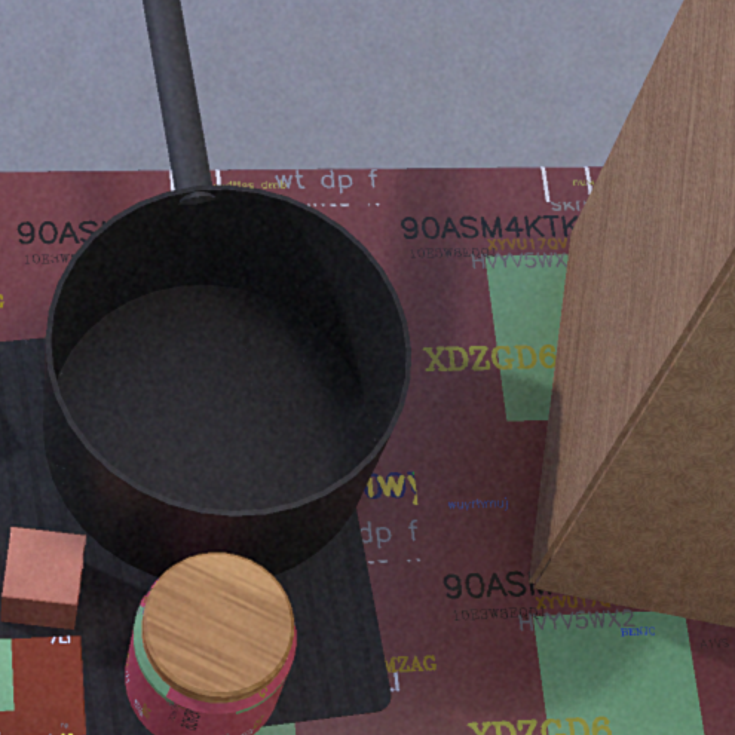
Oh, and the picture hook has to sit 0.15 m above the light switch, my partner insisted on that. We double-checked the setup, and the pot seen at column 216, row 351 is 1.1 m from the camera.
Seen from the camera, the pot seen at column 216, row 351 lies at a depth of 1.1 m.
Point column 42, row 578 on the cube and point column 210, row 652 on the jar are 0.09 m apart.
